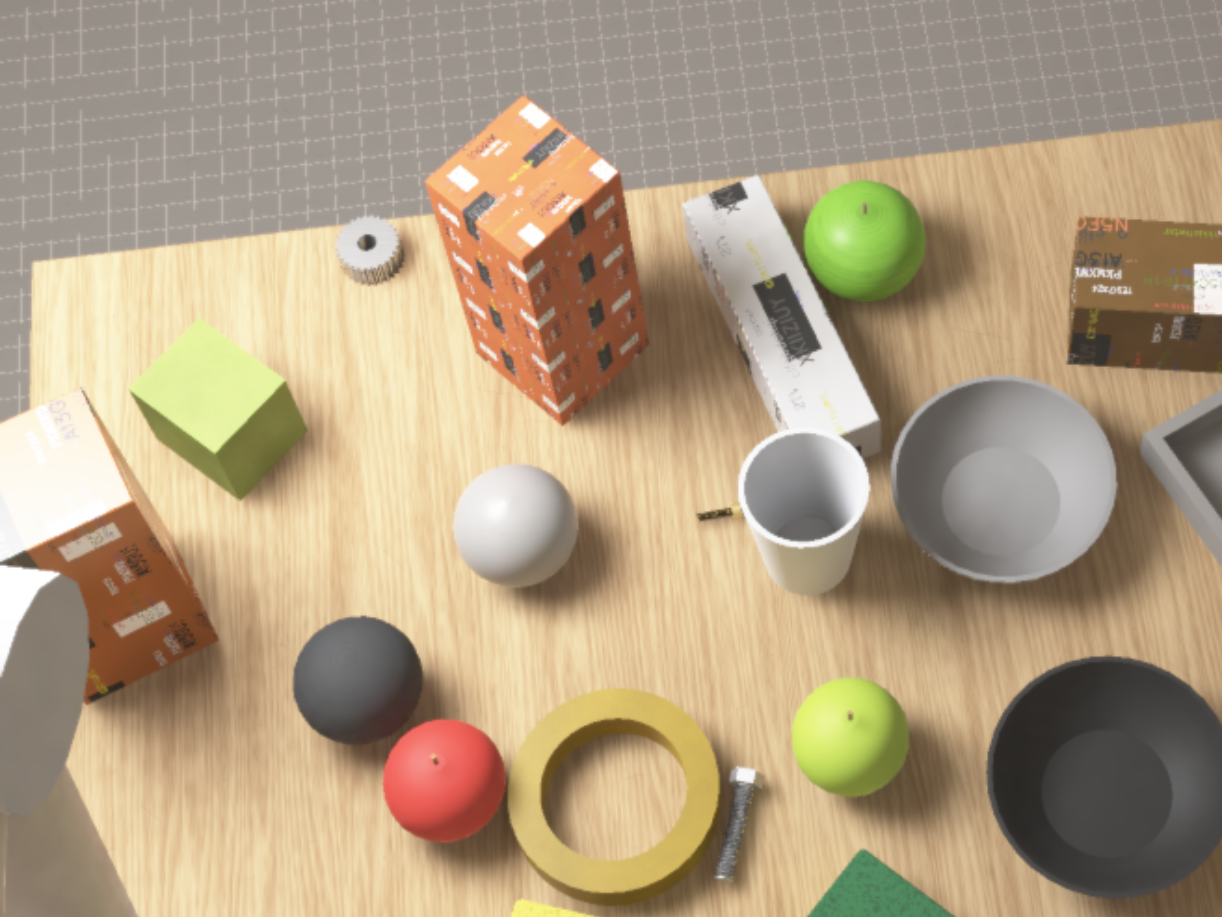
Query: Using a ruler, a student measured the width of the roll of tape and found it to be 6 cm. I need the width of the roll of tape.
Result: 6 cm
